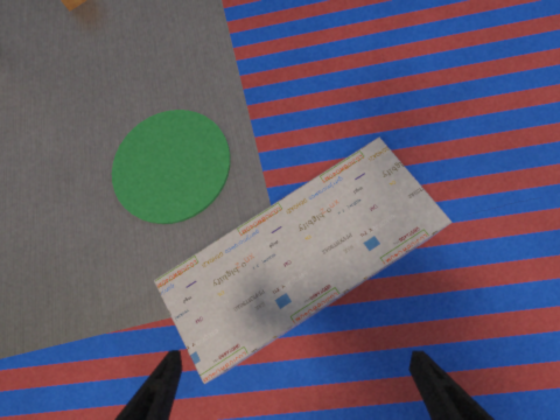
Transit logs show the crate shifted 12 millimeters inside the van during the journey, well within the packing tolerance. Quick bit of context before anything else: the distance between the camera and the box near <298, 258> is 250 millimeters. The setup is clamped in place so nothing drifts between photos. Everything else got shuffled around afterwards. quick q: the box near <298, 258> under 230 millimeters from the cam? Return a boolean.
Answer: False
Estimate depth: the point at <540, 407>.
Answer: 260 millimeters.
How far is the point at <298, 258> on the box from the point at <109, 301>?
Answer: 186 millimeters.
